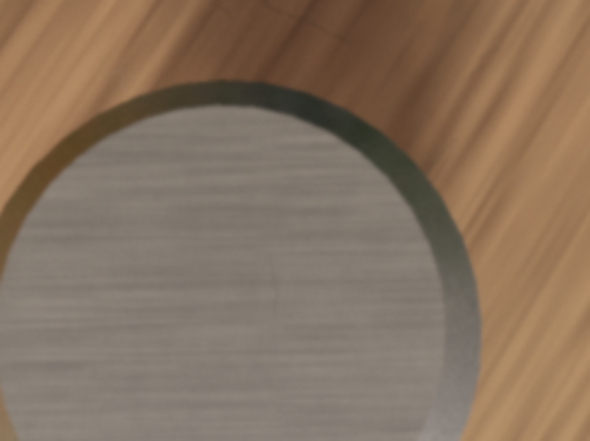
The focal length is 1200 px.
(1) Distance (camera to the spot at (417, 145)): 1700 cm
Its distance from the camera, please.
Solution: 1700 cm can't be right. It looks like about 25.9 cm.
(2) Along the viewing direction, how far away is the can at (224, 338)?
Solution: 11.9 cm.
